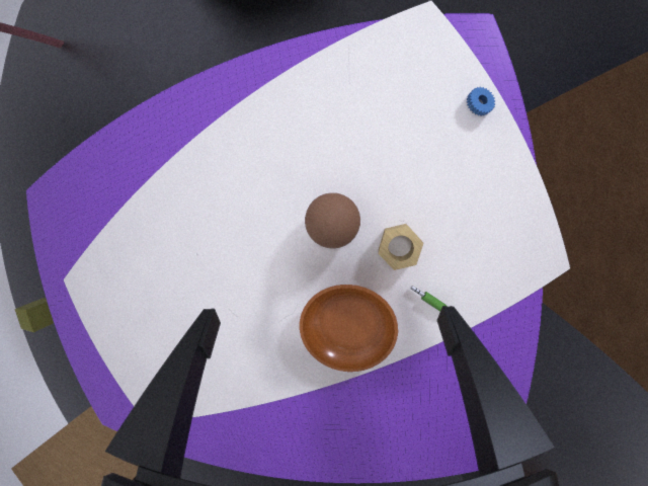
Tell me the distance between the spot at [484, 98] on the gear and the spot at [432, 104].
46 mm
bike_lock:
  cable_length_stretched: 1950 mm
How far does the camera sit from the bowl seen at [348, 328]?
250 mm
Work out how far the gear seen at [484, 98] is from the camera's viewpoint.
190 mm
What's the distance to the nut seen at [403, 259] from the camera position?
221 mm
